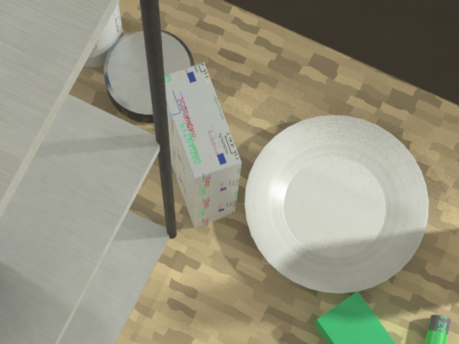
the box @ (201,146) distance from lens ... 875 millimetres
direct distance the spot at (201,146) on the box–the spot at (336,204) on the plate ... 208 millimetres
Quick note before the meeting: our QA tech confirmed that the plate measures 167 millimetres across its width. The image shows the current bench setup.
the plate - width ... 167 millimetres
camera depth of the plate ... 1032 millimetres
